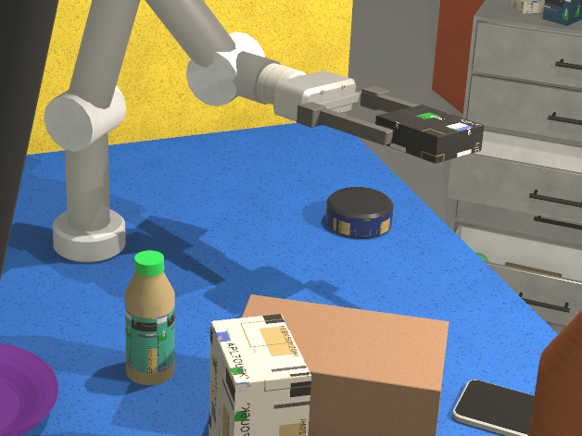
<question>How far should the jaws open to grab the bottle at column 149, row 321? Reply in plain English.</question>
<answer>Measured across, the bottle at column 149, row 321 comes to 1.9 in.</answer>
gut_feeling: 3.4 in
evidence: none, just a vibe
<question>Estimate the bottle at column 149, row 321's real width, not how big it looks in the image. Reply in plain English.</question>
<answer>The true width of the bottle at column 149, row 321 is 1.9 in.</answer>
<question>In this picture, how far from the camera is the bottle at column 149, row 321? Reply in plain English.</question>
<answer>In camera coordinates, the bottle at column 149, row 321 has a depth of 49.9 in.</answer>
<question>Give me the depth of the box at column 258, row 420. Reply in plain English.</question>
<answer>Measured from the camera, the box at column 258, row 420 is 41.7 in away.</answer>
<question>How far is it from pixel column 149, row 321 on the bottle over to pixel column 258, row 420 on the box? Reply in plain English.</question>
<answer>Going straight from pixel column 149, row 321 on the bottle to pixel column 258, row 420 on the box covers 9.4 in.</answer>
